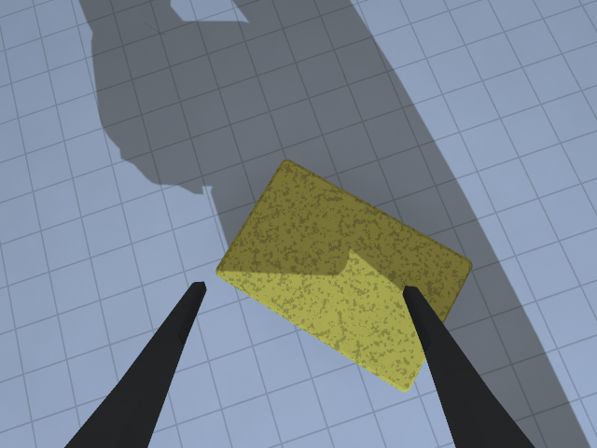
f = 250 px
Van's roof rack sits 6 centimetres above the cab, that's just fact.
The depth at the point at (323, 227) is 12 centimetres.
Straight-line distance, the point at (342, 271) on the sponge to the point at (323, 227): 2 centimetres.
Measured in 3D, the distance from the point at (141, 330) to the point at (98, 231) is 7 centimetres.
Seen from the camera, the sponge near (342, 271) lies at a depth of 12 centimetres.
